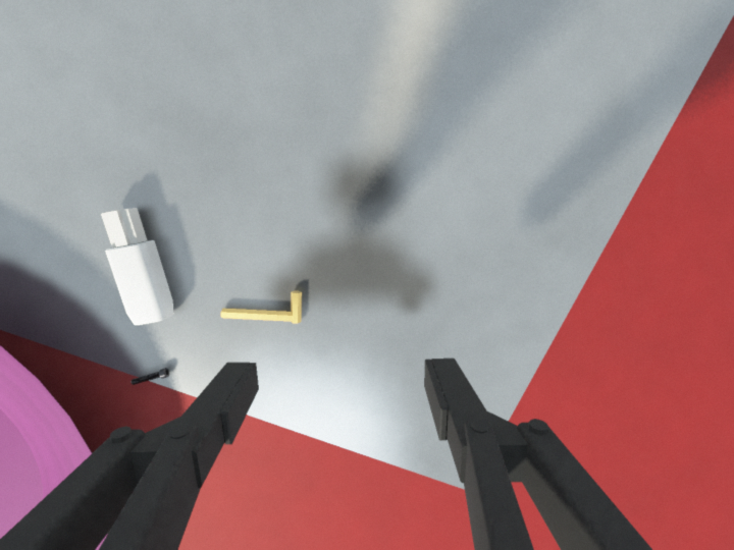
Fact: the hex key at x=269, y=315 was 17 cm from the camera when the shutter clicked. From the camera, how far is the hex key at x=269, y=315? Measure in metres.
0.17 metres
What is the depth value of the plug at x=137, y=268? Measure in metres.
about 0.156 metres
